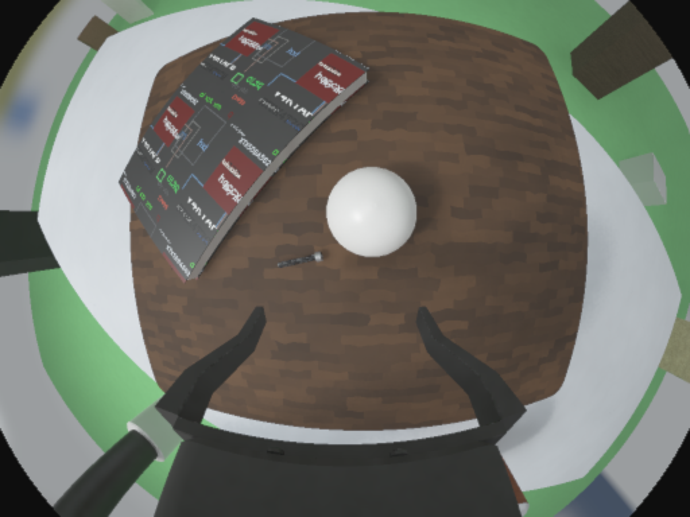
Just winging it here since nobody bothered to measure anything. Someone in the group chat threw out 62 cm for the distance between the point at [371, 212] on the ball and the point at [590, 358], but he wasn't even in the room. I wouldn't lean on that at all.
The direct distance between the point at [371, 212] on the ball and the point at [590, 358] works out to 33.9 cm.
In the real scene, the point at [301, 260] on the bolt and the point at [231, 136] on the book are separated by 11.7 cm, point to point.
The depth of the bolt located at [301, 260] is 17.8 cm.
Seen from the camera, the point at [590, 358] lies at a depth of 16.8 cm.
